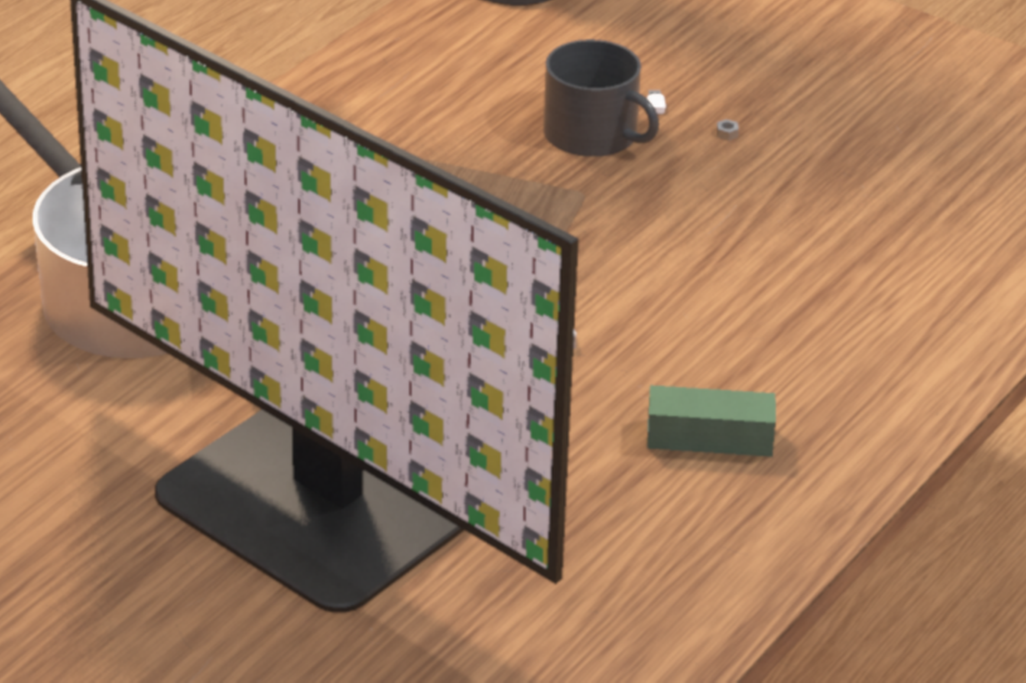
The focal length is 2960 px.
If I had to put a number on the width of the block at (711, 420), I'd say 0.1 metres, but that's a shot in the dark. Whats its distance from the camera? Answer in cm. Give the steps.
Actual size: about 5.2 cm
Edge pixels: (709, 452), (713, 389)
Size in the image = sqrt((713 - 709)^2 + (452 - 389)^2) = 63 px
Distance from the camera = focal length * actual size / size in the image = 2960 * 5.2 / 63 = 244.3 cm
